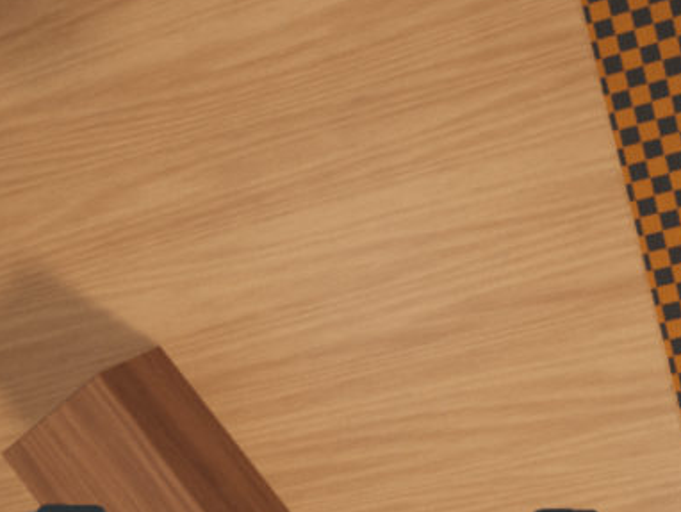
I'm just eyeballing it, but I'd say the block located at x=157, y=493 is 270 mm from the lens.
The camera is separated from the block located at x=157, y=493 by 231 mm.
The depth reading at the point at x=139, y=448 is 231 mm.
